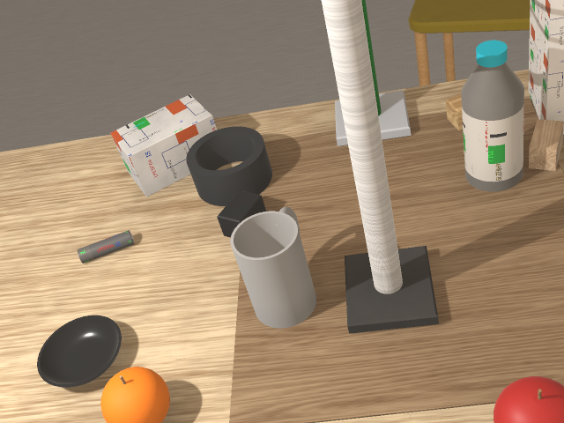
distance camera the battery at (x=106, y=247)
~33.7 inches
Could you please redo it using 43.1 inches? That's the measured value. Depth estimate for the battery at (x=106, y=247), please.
43.1 inches
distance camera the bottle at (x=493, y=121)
~37.4 inches
